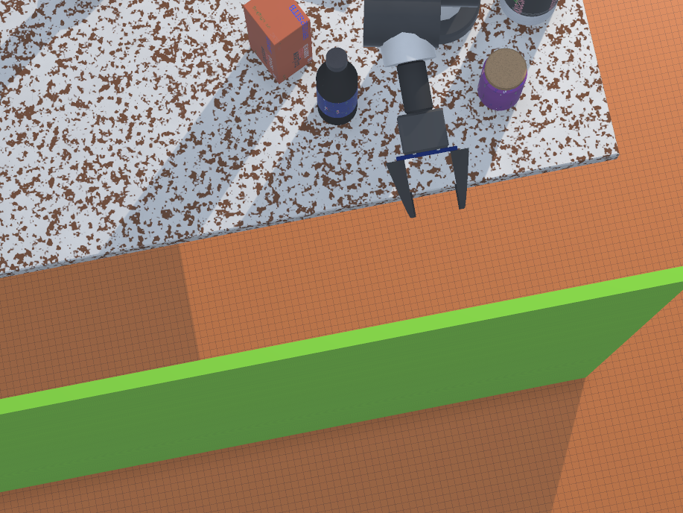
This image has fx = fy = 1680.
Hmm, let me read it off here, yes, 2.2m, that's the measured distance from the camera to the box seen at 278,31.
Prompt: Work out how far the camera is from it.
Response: 2.2m

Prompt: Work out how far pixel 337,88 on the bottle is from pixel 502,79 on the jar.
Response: ~0.23m

